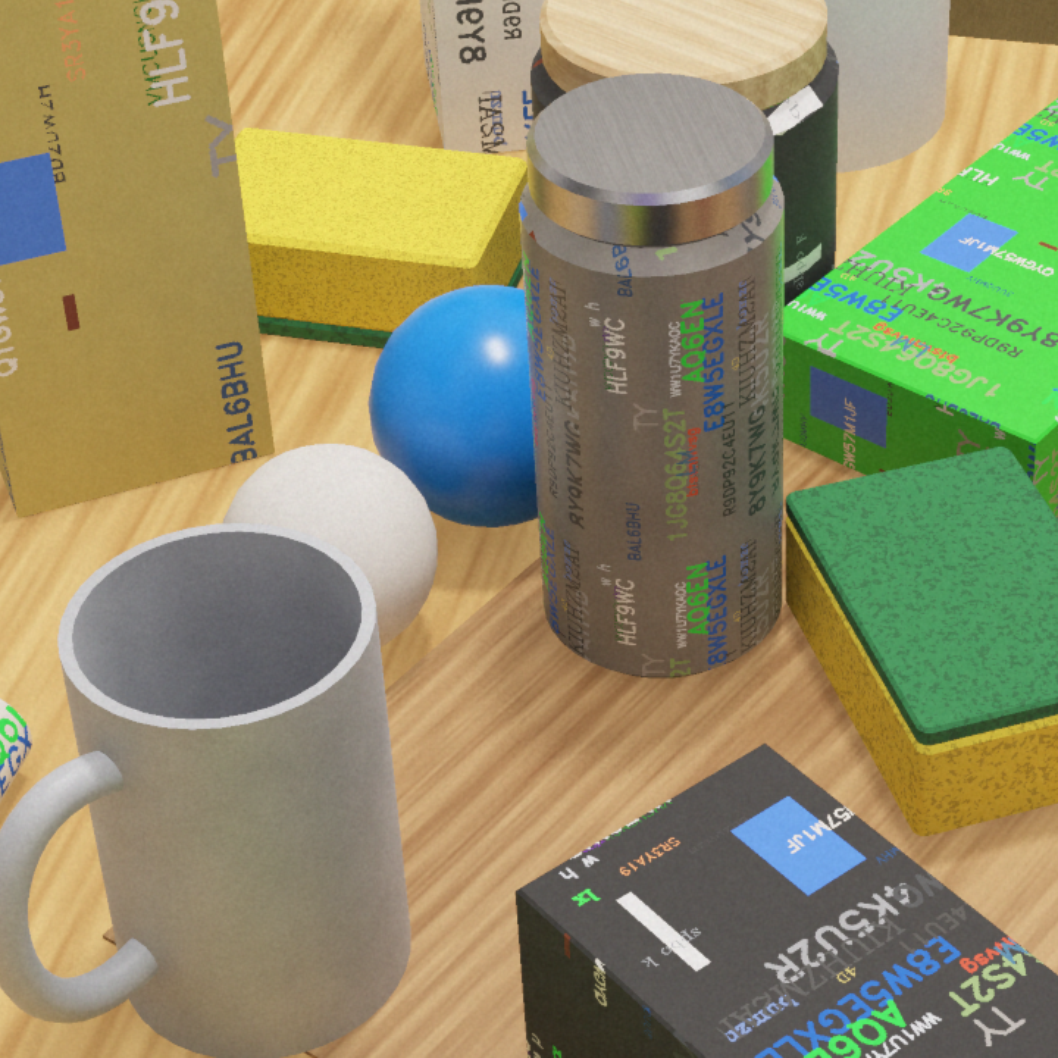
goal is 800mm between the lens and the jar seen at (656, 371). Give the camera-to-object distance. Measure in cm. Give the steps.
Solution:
Real size ~ 6.2 cm
Opposite edges: (529, 376), (782, 376)
Size in pixels = 782 - 529 = 253 px
Focal length ~ 2950 px
Distance = focal length * real size / size in pixels = 2950 * 6.2 / 253 = 72.3 cm
